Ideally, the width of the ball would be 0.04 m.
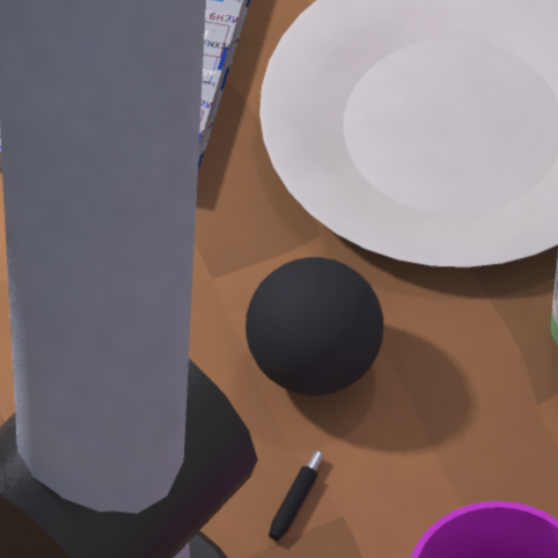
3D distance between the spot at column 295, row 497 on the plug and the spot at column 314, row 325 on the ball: 0.08 m
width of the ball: 0.06 m
